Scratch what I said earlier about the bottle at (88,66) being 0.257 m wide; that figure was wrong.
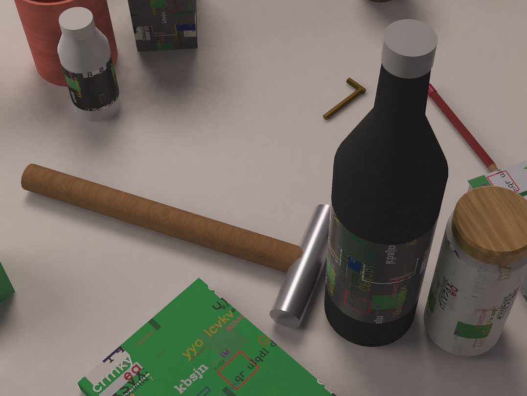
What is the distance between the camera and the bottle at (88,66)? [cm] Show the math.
Actual size ≈ 4.5 cm
Edge pixels: (63, 70), (111, 58)
Size in pixels = √((111 - 63)² + (70 - 58)²) = 49 px
Focal length ≈ 850 px
Distance from the camera = focal length · actual size / size in pixels = 850 · 4.5 / 49 = 78.1 cm
